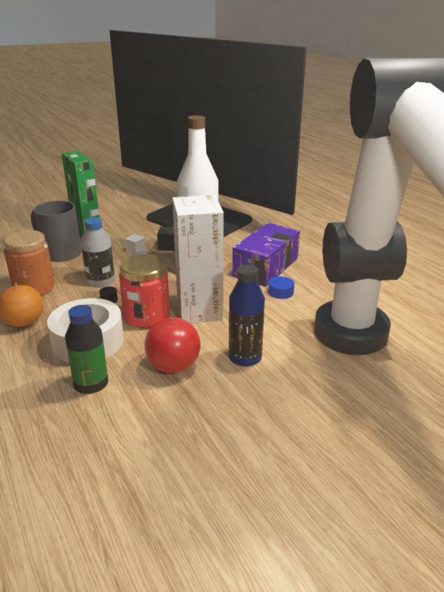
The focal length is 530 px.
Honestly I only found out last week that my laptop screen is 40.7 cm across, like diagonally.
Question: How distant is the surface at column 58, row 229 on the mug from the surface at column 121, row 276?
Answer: 27.4 cm

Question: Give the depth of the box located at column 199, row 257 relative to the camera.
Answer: 83.7 cm

